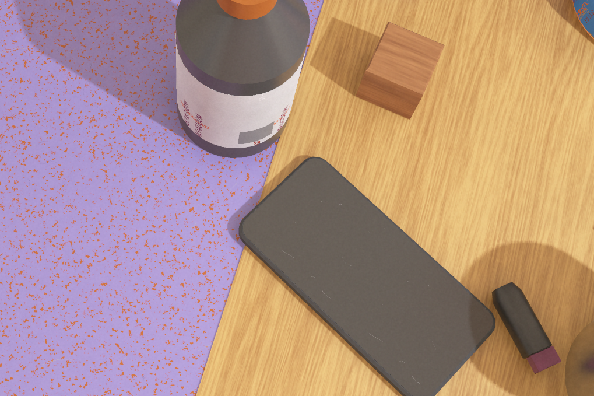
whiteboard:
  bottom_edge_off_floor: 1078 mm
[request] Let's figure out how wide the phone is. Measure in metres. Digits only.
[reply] 0.069
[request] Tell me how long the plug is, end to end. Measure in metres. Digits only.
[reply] 0.049
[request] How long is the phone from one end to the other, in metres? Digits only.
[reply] 0.141
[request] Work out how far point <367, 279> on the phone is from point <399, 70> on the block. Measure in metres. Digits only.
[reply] 0.12
